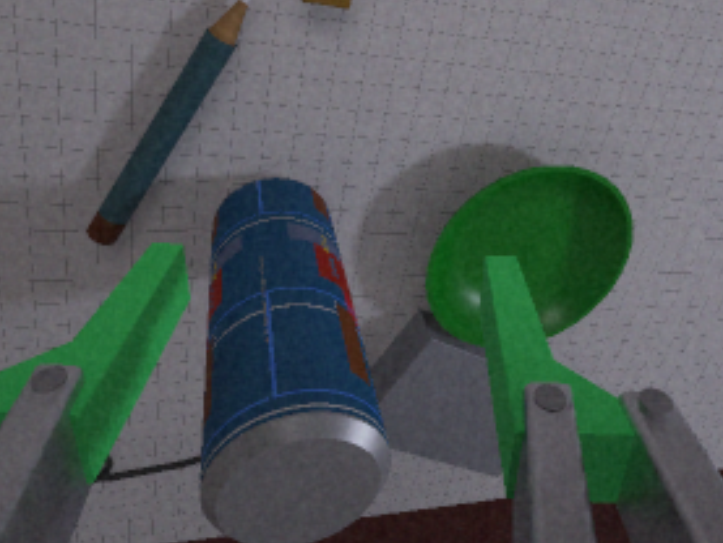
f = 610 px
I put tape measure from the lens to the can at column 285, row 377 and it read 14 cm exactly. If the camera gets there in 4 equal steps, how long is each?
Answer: That would be 3.5 cm.
